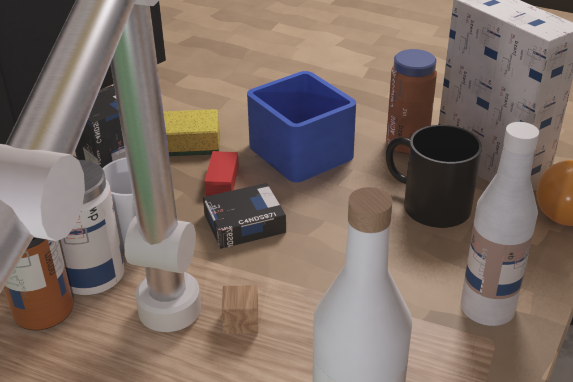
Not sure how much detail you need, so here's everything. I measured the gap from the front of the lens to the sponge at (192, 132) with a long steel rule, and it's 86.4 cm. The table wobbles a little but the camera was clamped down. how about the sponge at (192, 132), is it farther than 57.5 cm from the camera Yes.
